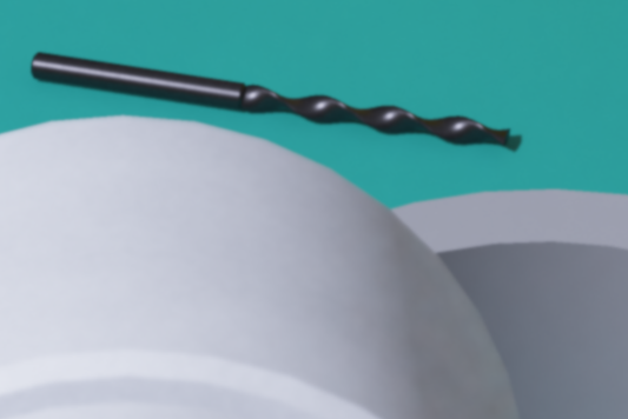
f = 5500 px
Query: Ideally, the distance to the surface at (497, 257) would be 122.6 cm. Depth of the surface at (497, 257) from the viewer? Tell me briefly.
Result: Seen from the camera, the surface at (497, 257) lies at a depth of 62.8 cm.
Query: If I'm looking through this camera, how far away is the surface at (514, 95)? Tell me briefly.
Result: The depth of the surface at (514, 95) is 72 cm.
